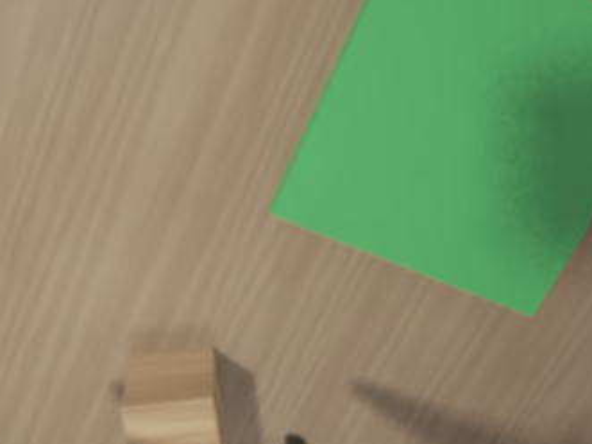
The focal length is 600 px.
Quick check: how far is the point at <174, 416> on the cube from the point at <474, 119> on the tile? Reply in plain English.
Straight-line distance, the point at <174, 416> on the cube to the point at <474, 119> on the tile: 11.2 cm.
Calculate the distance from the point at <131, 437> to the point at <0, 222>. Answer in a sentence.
The point at <131, 437> and the point at <0, 222> are 7.1 cm apart.
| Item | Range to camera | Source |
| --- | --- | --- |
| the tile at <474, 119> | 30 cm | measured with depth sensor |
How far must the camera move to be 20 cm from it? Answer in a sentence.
Going by the figure you gave, it's 10 cm.
